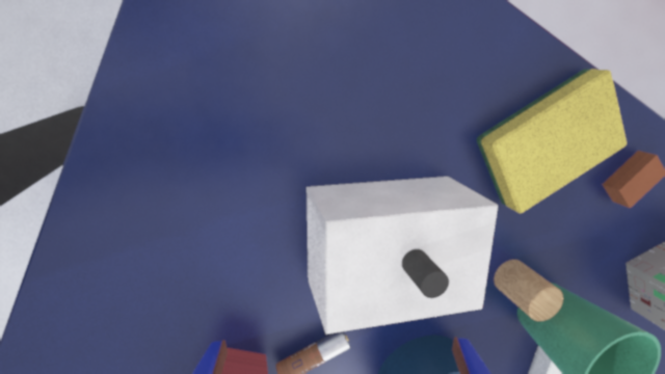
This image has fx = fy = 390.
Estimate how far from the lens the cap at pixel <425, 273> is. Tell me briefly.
Relative to the camera, the cap at pixel <425, 273> sits at a depth of 23.4 centimeters.
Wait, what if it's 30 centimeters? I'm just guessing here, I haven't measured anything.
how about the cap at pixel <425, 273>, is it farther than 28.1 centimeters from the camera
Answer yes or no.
no
